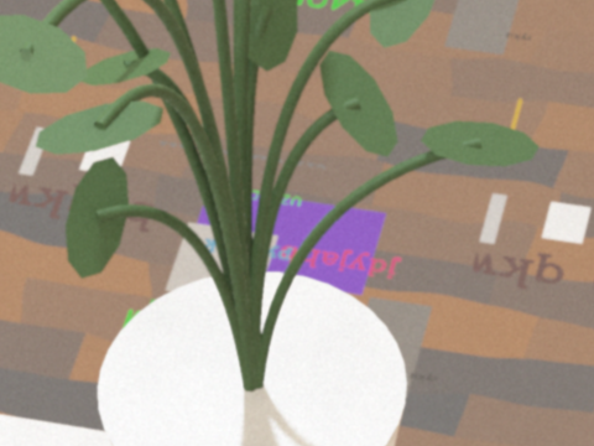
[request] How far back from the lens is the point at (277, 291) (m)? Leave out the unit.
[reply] 1.2
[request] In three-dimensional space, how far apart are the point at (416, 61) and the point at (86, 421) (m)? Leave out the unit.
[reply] 0.41
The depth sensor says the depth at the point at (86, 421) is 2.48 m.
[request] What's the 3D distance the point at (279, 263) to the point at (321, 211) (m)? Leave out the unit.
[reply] 0.06
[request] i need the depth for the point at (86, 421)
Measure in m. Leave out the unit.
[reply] 2.48
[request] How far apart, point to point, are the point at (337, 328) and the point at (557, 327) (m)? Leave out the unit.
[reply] 1.29
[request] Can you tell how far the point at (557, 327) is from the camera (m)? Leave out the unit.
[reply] 2.52
